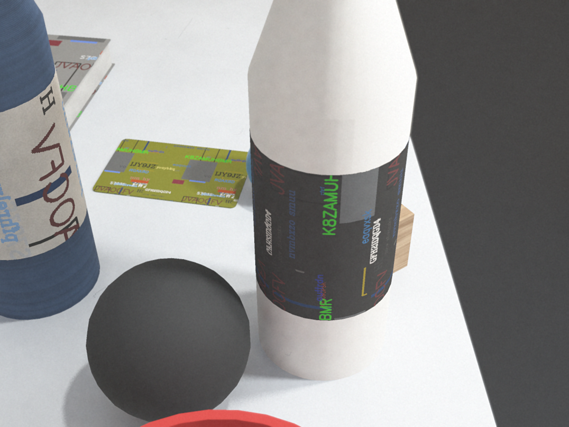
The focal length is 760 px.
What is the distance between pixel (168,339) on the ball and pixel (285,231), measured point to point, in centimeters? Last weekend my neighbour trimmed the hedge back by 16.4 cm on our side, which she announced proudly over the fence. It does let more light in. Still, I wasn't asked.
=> 5.9 cm.
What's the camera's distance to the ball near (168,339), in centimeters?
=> 27.9 cm.
